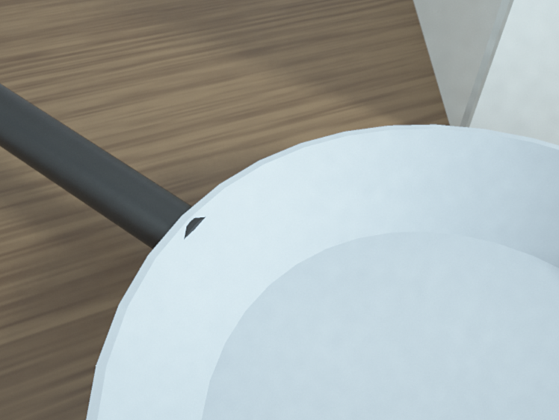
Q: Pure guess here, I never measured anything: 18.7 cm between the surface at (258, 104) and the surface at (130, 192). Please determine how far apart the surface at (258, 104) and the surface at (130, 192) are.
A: 14.2 cm
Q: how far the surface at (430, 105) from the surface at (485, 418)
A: 19.4 cm
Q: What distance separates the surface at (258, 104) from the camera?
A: 32.2 cm
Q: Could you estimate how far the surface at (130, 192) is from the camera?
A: 20 cm
